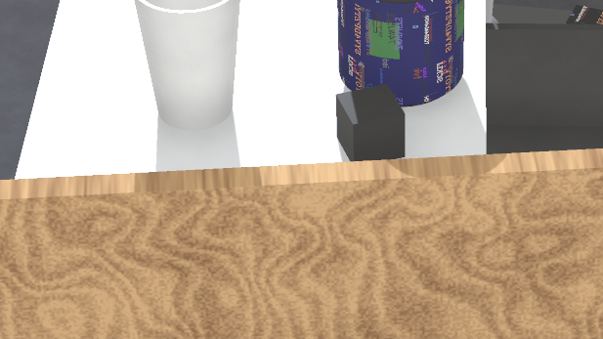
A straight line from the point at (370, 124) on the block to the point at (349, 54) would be 0.08 meters long.
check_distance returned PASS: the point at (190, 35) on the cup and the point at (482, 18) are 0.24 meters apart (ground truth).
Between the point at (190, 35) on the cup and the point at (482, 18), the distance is 0.24 meters.
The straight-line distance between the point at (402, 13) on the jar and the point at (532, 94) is 0.24 meters.
